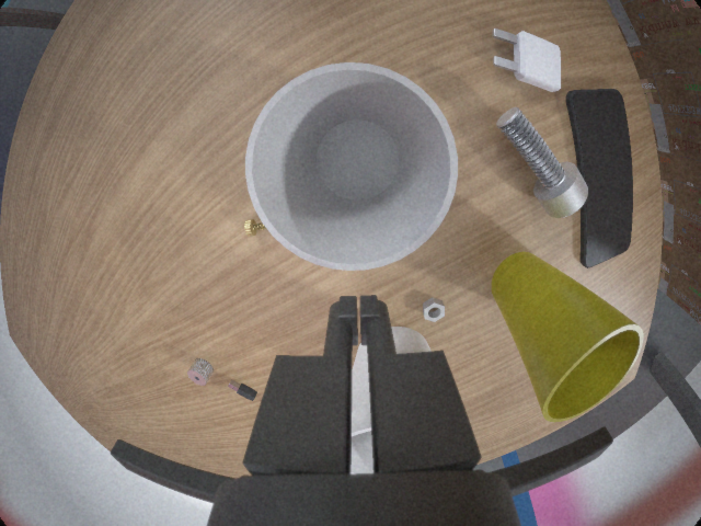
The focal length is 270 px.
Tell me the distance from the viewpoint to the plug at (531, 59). Approximately 11 centimeters.
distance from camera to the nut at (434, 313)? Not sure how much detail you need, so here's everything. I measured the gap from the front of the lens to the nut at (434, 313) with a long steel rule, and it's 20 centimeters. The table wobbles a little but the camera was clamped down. I'll go with the given 20 centimeters.
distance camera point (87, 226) That's 19.3 centimeters.
